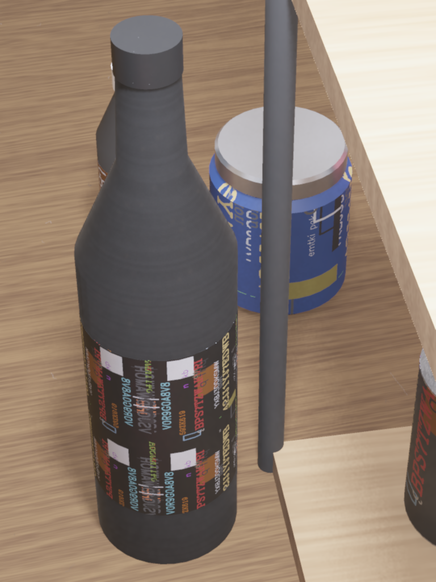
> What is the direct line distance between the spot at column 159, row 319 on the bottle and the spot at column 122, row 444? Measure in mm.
Somewhere around 90 mm.
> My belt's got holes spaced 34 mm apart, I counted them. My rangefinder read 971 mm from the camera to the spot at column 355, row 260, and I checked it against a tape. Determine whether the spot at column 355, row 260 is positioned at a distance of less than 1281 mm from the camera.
yes
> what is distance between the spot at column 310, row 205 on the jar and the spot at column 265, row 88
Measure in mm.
It comes to 211 mm.
